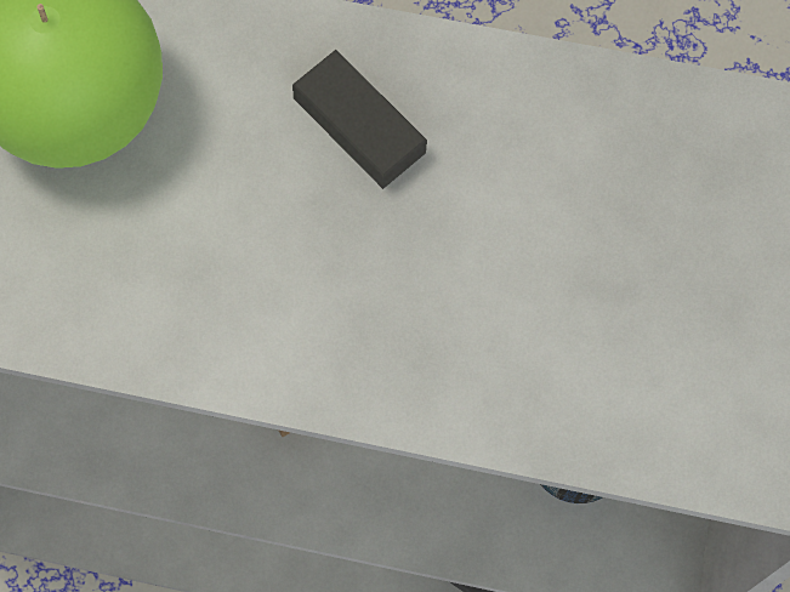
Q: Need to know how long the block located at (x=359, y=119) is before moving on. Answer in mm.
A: 59 mm
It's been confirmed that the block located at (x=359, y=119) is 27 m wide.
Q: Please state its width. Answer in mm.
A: It looks closer to 27 mm, so I'd double-check that 27 m.
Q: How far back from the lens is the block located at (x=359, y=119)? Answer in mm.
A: 699 mm
